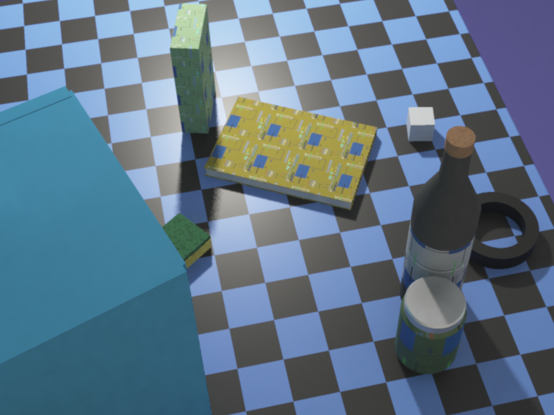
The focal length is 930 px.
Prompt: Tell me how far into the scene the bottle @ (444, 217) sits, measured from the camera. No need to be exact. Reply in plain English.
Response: Approximately 101 cm.

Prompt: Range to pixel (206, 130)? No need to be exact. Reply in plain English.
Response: I'd estimate 136 cm.

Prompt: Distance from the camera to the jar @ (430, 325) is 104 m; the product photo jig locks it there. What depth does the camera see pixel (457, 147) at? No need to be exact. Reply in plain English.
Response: Its depth is about 94 cm.

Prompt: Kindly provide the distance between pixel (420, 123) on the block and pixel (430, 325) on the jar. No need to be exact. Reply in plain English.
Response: roughly 38 cm

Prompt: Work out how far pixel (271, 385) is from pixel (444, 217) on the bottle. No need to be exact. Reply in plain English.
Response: Roughly 30 cm.

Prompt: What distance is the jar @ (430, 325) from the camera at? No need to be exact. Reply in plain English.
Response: That 104 m doesn't fit this picture. I'd estimate 104 cm.

